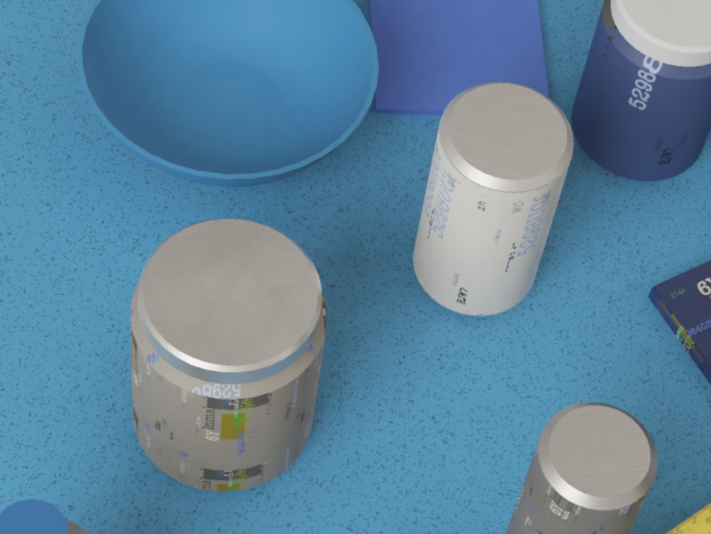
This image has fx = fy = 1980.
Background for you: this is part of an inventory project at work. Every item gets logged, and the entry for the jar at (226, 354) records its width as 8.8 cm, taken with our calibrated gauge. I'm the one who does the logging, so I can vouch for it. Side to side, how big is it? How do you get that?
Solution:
True size = 8.8 cm, as given
Answer: 8.8 cm
